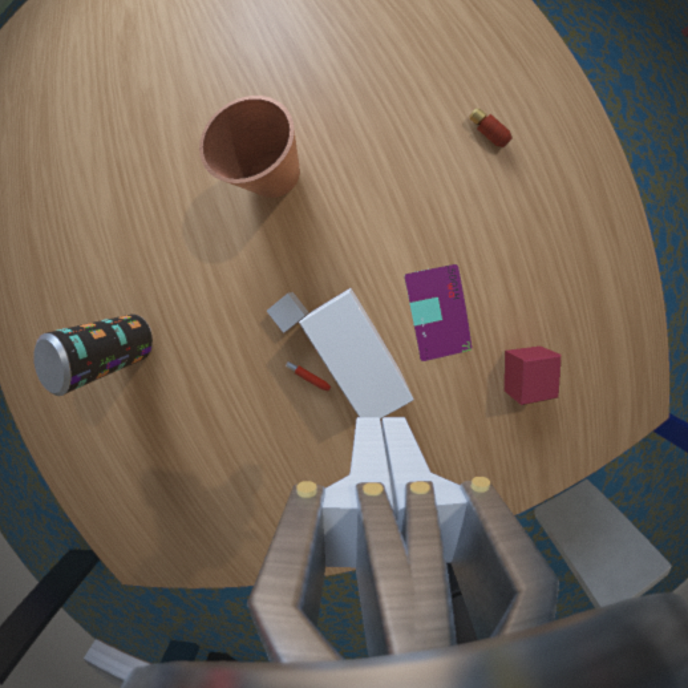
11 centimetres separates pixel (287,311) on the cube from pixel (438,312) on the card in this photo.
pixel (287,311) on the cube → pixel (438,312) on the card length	11 centimetres.
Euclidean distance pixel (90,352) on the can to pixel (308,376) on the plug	16 centimetres.
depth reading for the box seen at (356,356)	18 centimetres.
